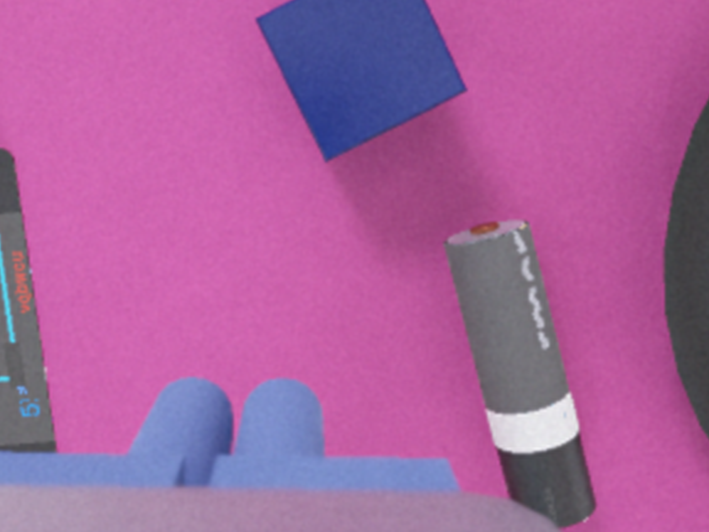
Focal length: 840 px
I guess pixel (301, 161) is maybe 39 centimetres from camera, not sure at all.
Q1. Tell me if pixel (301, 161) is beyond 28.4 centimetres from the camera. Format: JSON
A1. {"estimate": false}

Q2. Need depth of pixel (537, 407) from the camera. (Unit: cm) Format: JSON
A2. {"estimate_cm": 17.9}

